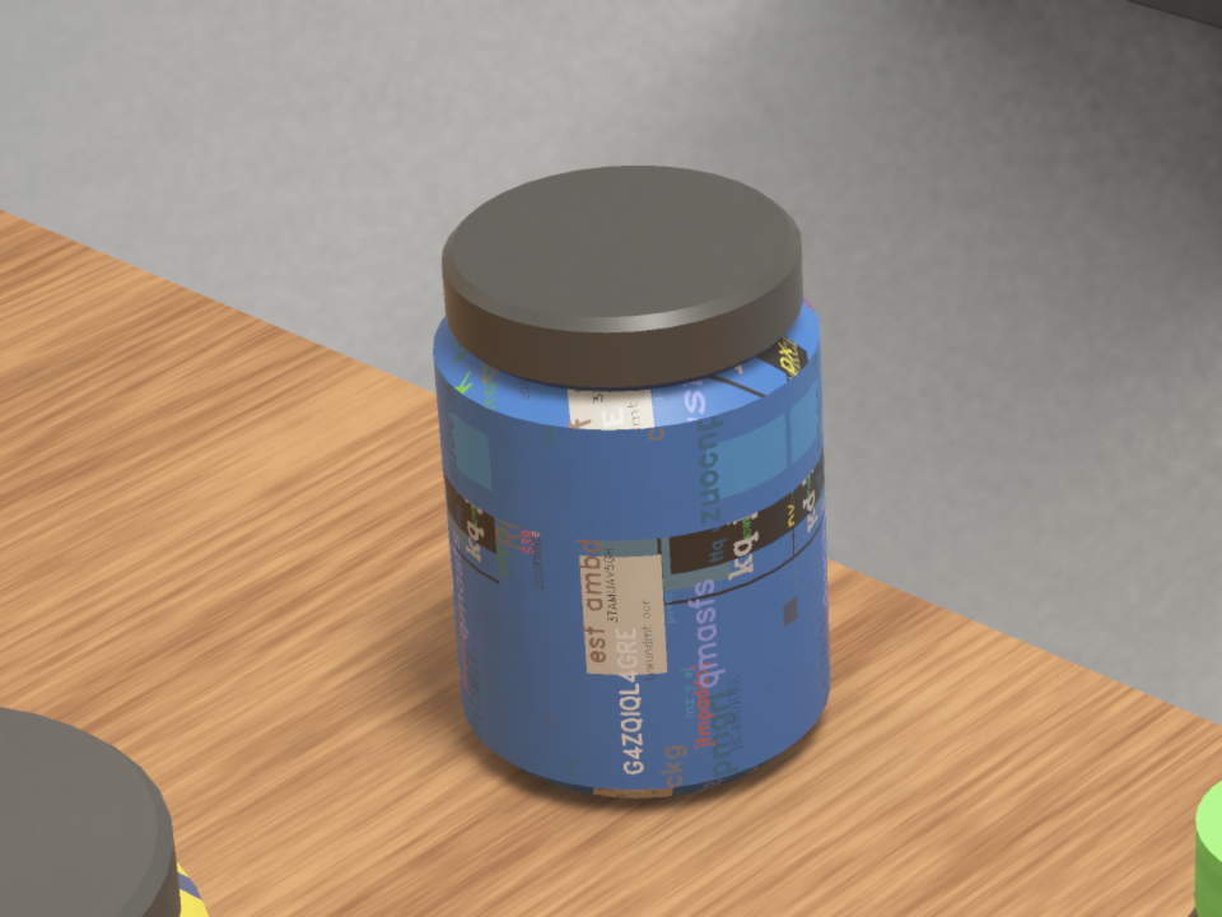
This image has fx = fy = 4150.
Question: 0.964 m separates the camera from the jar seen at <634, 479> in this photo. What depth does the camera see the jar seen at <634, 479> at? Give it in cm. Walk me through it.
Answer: Depth = 96.4 cm (as stated)
So the depth is 96.4 cm.
